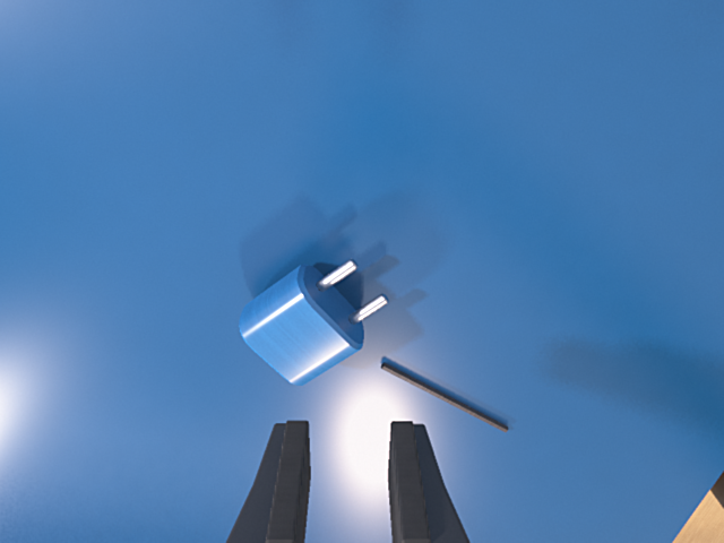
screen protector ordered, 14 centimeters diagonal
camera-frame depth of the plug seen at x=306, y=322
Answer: Around 17 centimeters
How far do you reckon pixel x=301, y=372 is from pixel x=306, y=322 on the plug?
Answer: Around 2 centimeters
